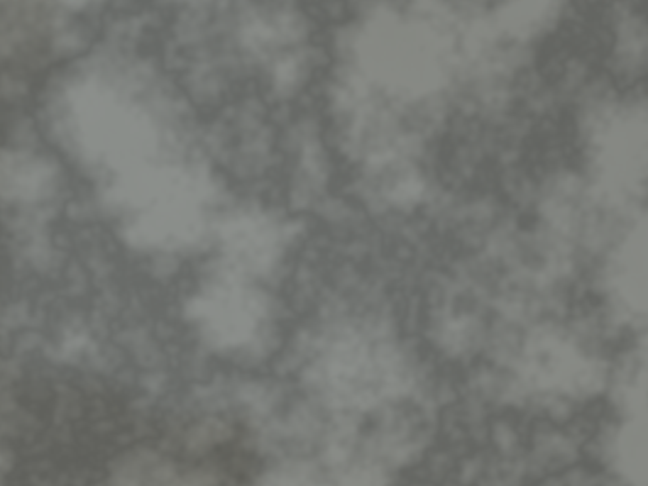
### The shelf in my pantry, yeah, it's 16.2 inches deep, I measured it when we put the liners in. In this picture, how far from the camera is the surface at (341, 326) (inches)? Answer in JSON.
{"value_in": 9.9}

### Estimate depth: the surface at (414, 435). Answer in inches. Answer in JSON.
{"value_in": 10.2}

